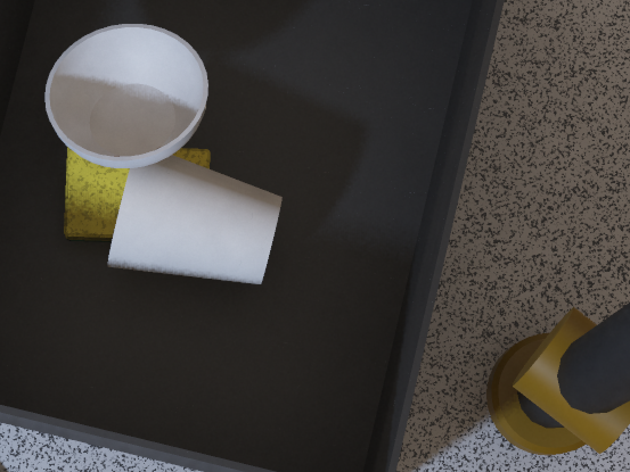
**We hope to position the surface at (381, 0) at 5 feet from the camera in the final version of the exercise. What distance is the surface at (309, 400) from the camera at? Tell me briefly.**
The camera is 6 feet from the surface at (309, 400).

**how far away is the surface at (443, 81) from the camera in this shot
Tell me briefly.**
The camera is 6 feet from the surface at (443, 81).

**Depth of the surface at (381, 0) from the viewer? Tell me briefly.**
6 feet from the camera.

